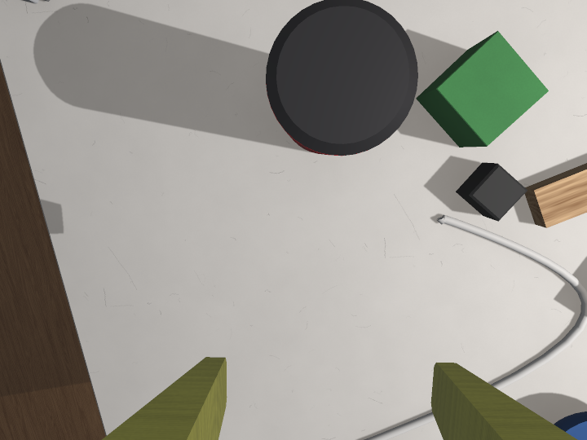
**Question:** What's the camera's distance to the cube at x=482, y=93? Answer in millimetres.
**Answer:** I'd estimate 230 mm.

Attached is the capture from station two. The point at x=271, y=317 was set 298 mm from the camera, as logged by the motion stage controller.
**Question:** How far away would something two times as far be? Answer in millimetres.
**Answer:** It works out to 596 mm.

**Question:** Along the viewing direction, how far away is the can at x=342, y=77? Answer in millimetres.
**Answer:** The depth is 143 mm.

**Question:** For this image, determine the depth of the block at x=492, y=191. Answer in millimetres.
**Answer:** Depth: 255 mm.

